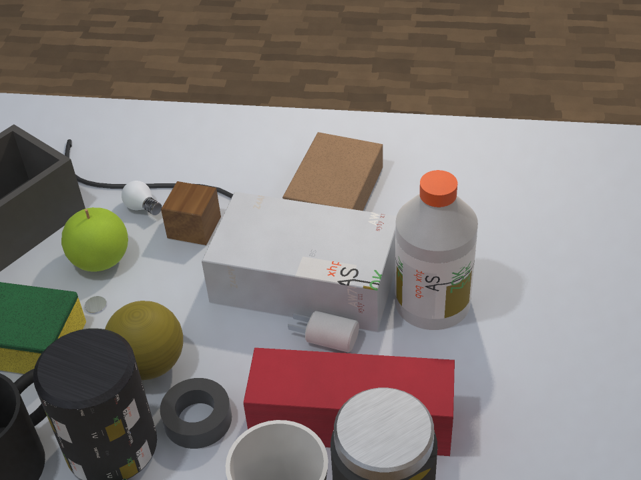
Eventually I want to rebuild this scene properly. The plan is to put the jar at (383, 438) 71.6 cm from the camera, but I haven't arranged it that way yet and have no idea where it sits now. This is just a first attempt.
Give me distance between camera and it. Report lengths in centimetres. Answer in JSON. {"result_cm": 62.2}
